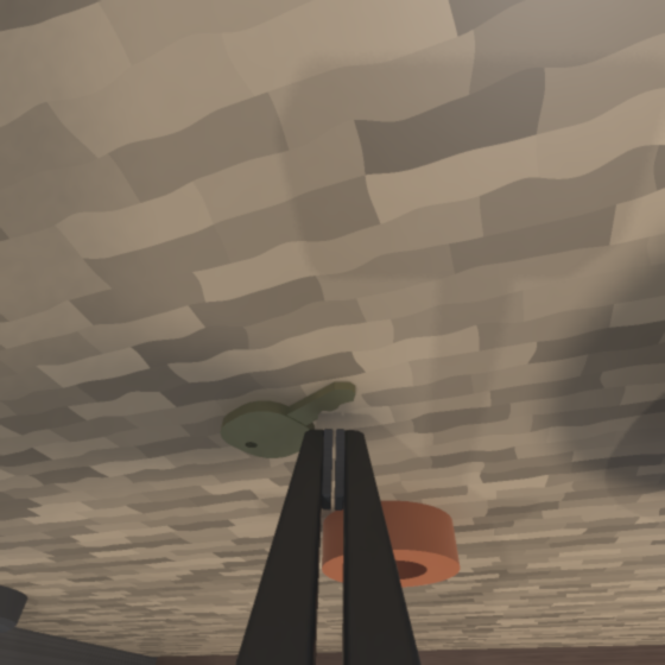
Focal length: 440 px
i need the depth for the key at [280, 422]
13 centimetres
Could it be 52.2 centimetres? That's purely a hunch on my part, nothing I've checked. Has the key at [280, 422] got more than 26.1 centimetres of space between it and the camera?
no
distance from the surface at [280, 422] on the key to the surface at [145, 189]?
7.6 centimetres
